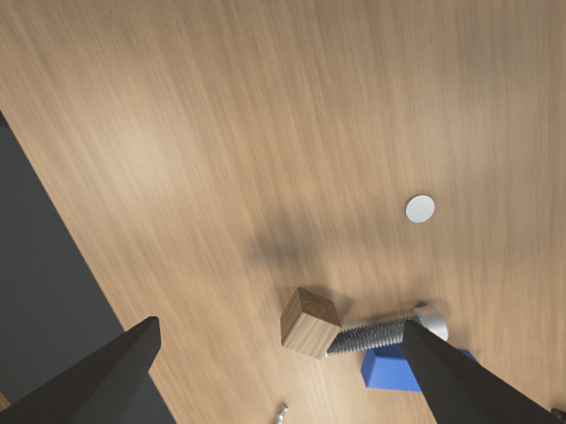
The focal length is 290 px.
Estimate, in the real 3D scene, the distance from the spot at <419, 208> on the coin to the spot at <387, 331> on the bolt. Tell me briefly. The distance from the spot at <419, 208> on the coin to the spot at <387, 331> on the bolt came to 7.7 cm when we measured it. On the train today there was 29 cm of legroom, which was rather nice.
7.7 cm

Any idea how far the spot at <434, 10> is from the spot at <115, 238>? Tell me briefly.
It comes to 20.3 cm.

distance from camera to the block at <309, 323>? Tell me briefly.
The depth is 15.7 cm.

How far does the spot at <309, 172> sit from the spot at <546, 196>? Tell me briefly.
I get 14 cm.

